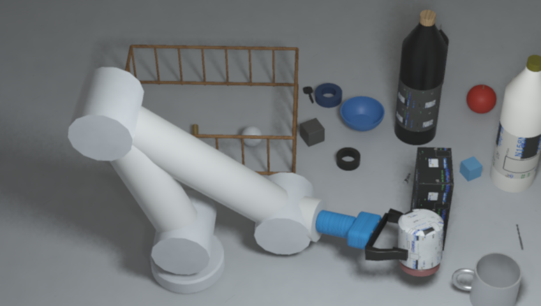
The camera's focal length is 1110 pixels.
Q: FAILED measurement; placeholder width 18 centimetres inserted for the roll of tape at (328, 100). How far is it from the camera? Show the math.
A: Physical size ~ 5.6 cm
Edges: (315, 95), (341, 95)
Size in pixels = 341 - 315 = 26 px
Depth = focal length * physical size / size in pixels = 1110 * 5.6 / 26 = 239.1 cm
